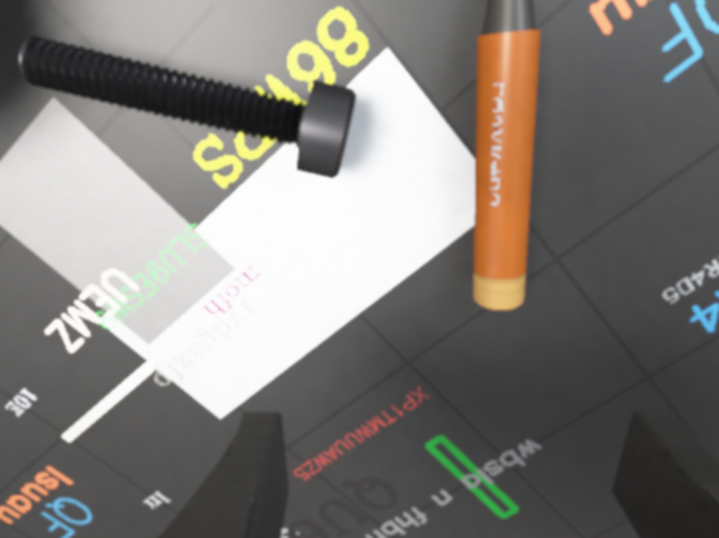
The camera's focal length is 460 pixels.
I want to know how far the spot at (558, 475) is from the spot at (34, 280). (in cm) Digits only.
16.5
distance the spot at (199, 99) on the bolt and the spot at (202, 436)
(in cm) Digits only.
10.2
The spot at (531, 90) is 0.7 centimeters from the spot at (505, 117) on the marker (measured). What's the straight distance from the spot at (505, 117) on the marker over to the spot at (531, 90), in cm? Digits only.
0.7
